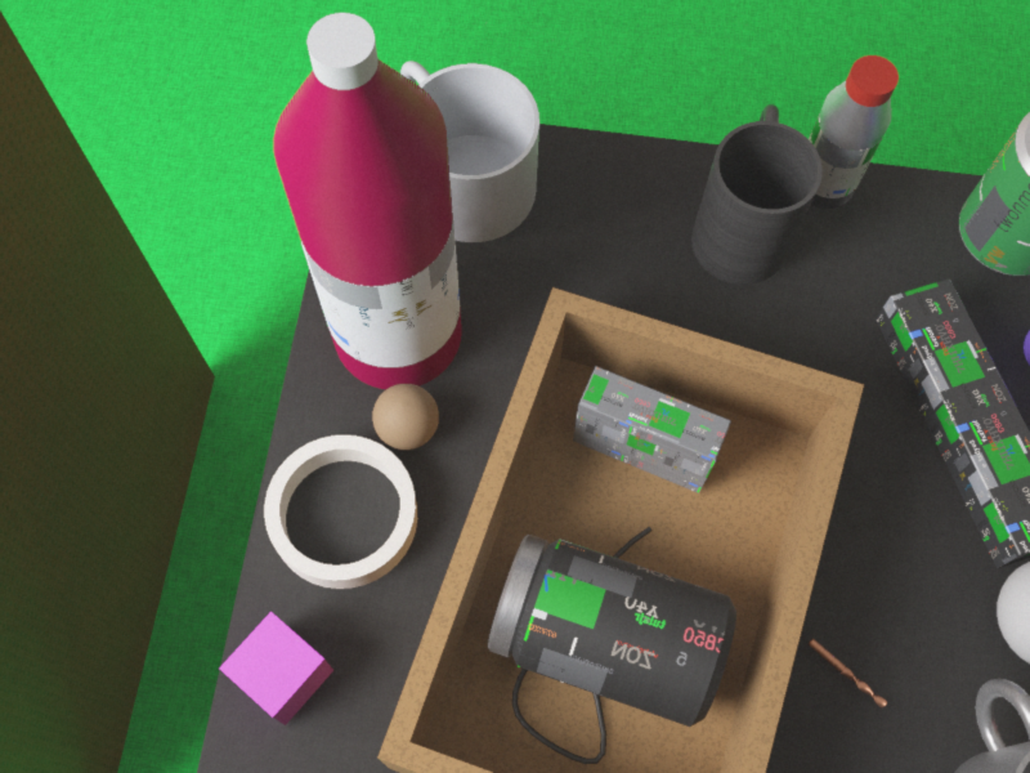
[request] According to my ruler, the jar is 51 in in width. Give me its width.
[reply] 51 in can't be right. It looks like about 3 in.
